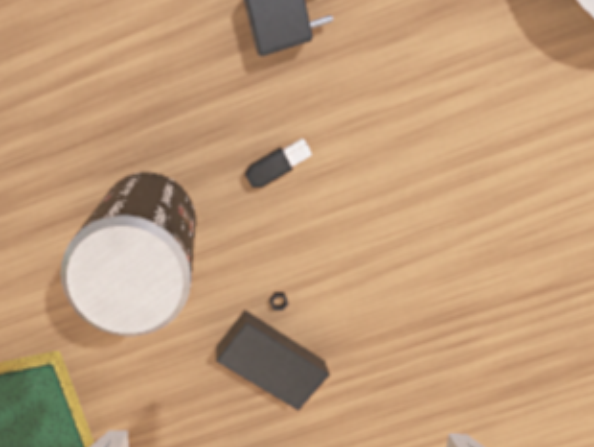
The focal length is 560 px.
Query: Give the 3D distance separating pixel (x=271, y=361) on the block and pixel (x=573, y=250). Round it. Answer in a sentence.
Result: That's roughly 24 cm.
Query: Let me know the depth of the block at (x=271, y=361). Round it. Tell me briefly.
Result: Approximately 41 cm.
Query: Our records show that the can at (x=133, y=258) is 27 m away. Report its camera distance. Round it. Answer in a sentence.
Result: I think there's been a mix-up: it looks like 27 cm, not 27 m.
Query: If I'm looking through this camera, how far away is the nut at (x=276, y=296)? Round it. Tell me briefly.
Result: Estimated at 41 cm.
